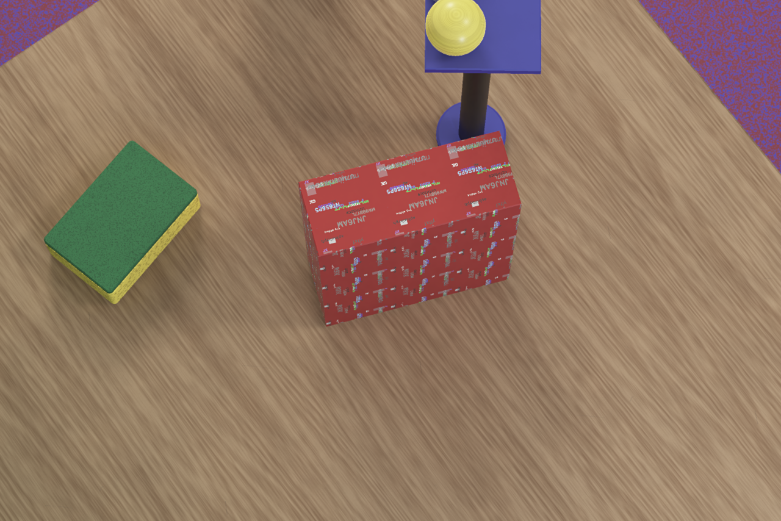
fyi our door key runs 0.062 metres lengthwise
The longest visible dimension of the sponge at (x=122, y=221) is 0.11 metres.
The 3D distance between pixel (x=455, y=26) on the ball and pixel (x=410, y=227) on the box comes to 0.16 metres.
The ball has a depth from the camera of 1.61 metres.
